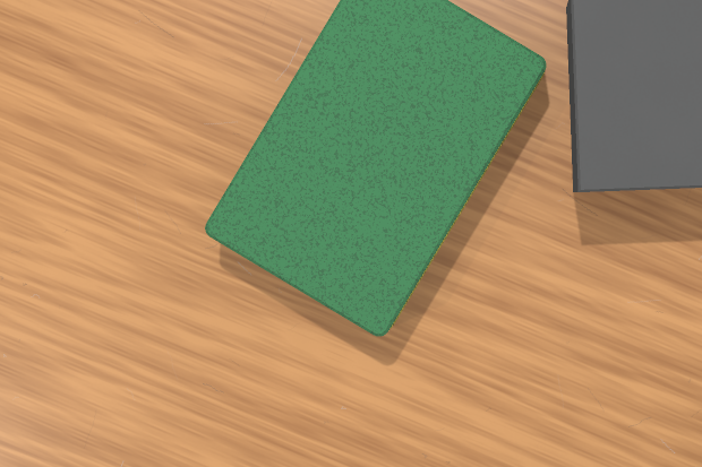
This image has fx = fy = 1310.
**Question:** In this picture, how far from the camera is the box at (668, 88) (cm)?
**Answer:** Approx. 42.2 cm

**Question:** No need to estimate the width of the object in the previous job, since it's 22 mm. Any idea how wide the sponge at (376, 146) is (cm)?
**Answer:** Approx. 7 cm

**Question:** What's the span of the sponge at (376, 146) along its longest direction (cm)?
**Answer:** Approx. 10.7 cm

